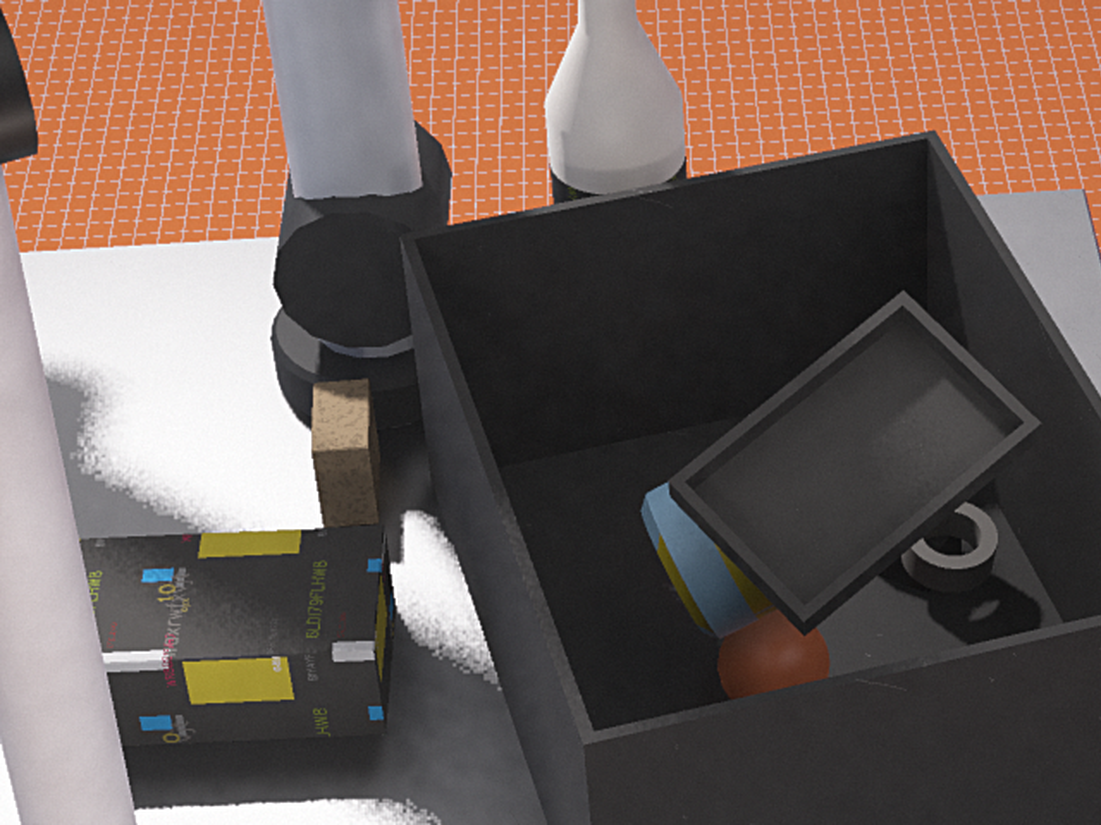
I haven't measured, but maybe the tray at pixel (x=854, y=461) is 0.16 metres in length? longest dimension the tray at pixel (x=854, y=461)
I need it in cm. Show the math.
Depth ~ 150.5 cm
Edge pixels: (733, 561), (973, 360)
Span in the image = sqrt((973 - 733)**2 + (561 - 360)**2) = 313 px
Focal length ~ 3120 px
Physical span = depth * span in the image / focal length = 150.5 * 313 / 3120 = 15.1 cm
